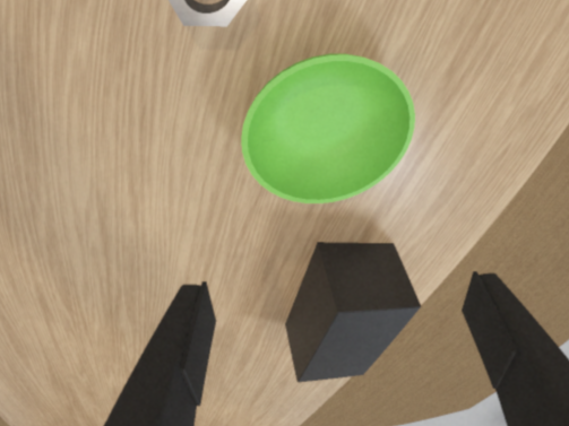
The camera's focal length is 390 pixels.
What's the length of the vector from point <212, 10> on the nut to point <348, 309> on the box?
19.3 centimetres
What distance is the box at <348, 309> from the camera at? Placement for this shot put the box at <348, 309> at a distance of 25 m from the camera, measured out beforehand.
Roughly 24.8 centimetres. The 25 m figure must have the wrong number or unit.
